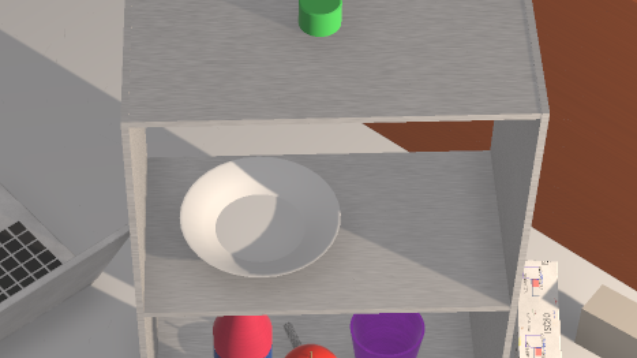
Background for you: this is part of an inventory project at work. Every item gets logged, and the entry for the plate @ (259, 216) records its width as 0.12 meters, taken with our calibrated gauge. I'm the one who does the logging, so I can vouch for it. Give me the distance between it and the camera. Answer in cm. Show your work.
Real span = 12.0 cm (your figure)
Edges: (180, 217), (340, 217)
Span in pixels = 340 - 180 = 160 px
Focal length ≈ 1900 px
Distance from the camera = focal length × real span / span in pixels = 1900 × 12.0 / 160 = 142.5 cm
